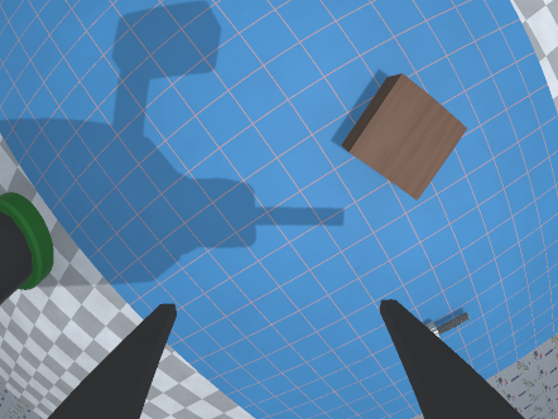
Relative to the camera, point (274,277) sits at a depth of 8.9 inches.
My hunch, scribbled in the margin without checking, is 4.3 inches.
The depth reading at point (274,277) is 8.9 inches.
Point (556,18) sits 5.8 inches from the camera.
